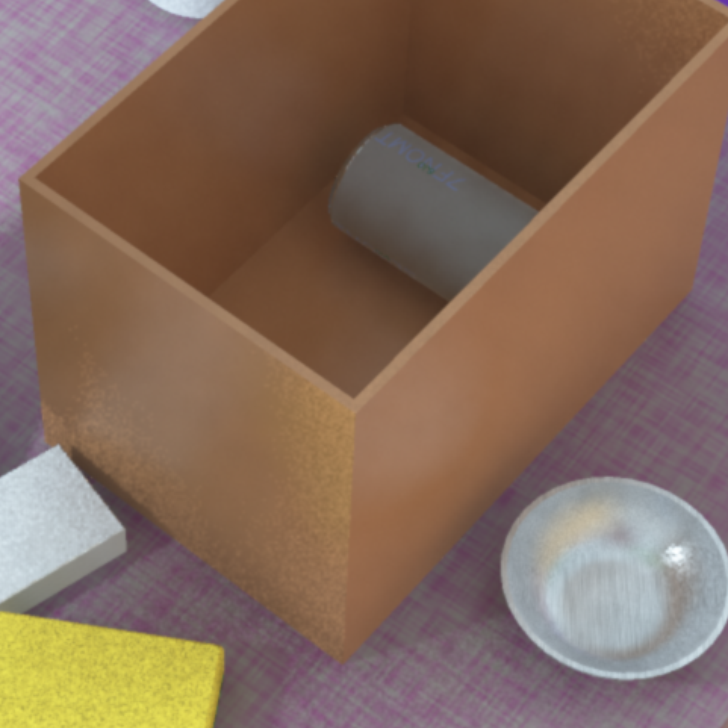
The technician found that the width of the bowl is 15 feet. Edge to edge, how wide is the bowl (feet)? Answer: That 15 feet doesn't fit this picture. I'd estimate 0.4 feet.
